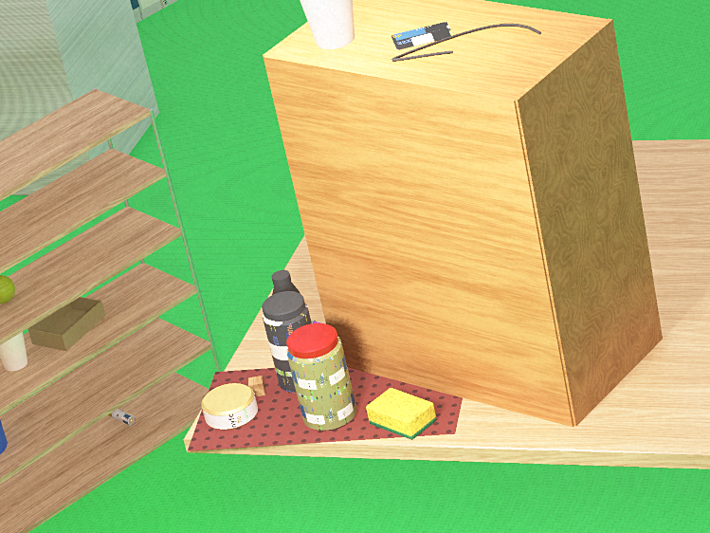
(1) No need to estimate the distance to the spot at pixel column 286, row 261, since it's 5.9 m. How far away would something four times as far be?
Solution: That would be 23.6 m.
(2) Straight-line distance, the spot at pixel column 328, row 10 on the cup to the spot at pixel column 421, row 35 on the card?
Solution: 0.14 m
